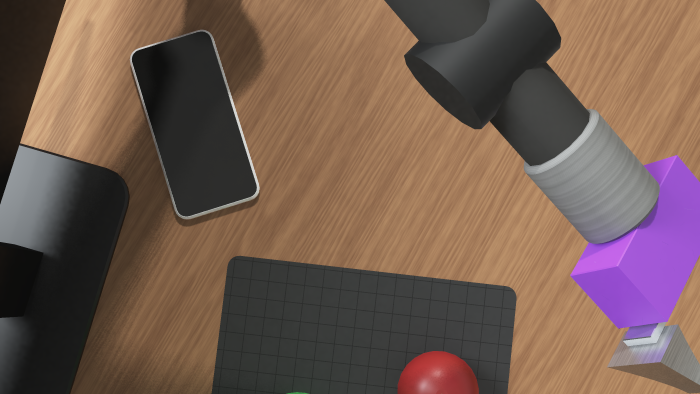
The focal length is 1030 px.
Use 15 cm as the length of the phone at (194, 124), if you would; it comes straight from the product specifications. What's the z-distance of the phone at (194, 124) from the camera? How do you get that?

Real size ~ 15.0 cm (given)
Opposite edges: (167, 39), (220, 209)
Size in pixels = sqrt((220 - 167)**2 + (209 - 39)**2) = 178 px
Depth = focal length * real size / size in pixels = 1030 * 15.0 / 178 = 86.8 cm
